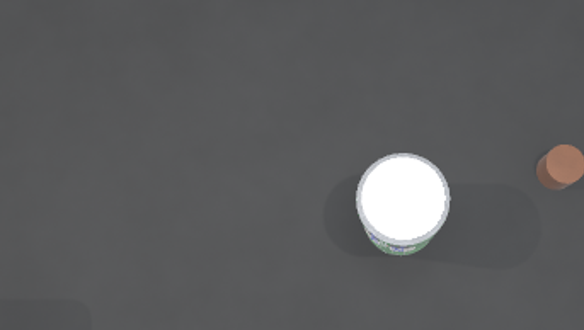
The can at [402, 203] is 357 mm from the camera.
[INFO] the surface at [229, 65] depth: 540 mm
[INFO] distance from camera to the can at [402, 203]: 357 mm
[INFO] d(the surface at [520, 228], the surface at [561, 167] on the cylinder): 68 mm
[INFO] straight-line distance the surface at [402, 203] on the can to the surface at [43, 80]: 380 mm
